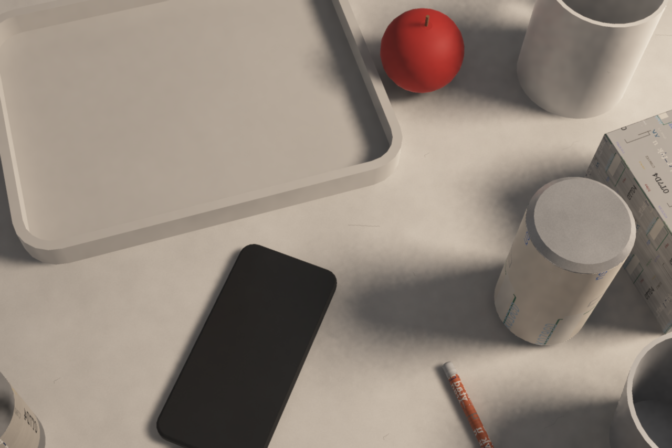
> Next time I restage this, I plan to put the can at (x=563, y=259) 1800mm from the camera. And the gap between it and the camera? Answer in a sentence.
It's roughly 568mm from the lens.
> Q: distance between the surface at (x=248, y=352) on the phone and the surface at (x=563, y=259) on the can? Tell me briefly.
221mm
